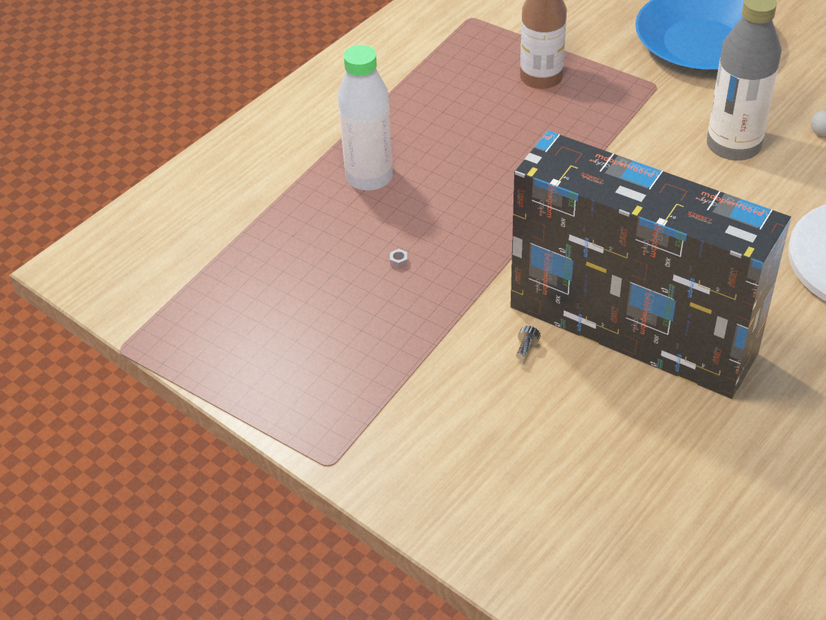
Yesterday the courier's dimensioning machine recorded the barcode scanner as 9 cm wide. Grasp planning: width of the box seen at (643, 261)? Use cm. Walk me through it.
Distance from the camera ≈ 111.6 cm
Endpoints: (512, 219), (768, 310)
Size in the image = √((768 - 512)² + (310 - 219)²) = 272 px
Focal length ≈ 1340 px
Physical size = distance from the camera · size in the image / focal length = 111.6 · 272 / 1340 = 22.7 cm
